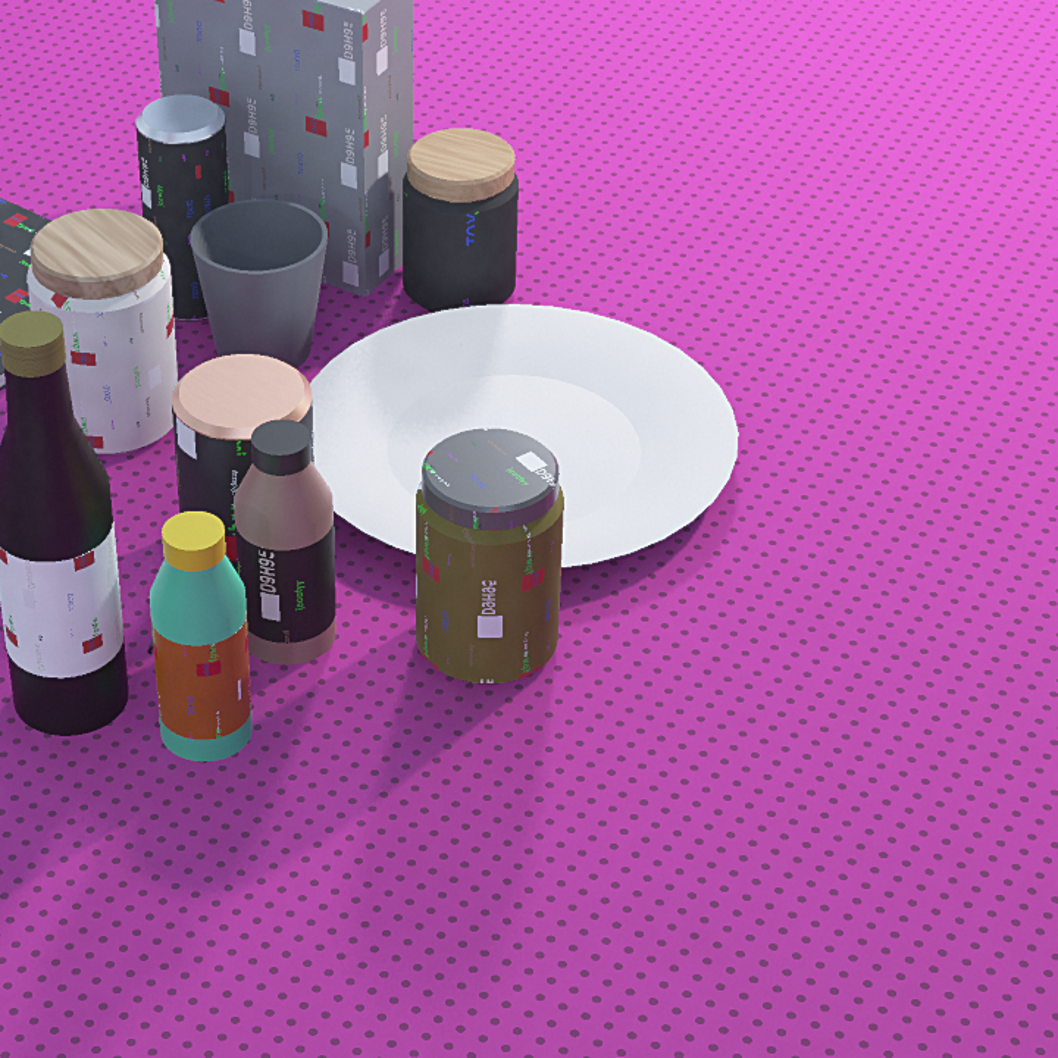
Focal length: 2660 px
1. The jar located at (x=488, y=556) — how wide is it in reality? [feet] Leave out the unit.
0.2
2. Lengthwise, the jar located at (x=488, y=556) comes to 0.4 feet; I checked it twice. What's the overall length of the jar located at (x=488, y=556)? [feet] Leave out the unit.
0.4
